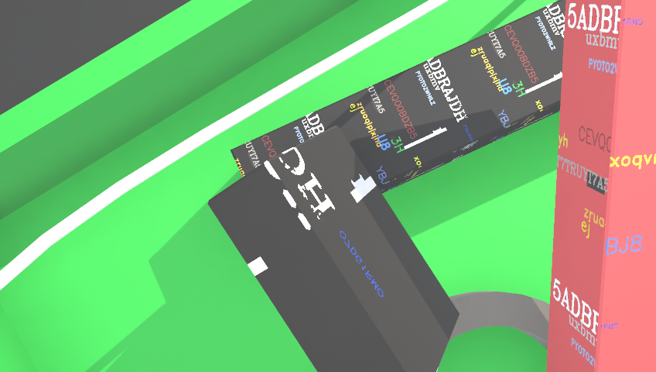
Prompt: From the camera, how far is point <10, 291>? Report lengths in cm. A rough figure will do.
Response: The camera is separated from point <10, 291> by 34cm.

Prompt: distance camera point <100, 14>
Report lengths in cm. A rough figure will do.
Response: The z-distance from the camera to point <100, 14> is 36cm.

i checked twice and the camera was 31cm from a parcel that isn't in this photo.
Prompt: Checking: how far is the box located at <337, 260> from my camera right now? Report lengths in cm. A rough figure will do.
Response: Along the camera's viewing axis, the box located at <337, 260> is 23cm out.

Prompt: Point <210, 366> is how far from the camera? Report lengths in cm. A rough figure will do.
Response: Relative to the camera, point <210, 366> sits at a depth of 34cm.

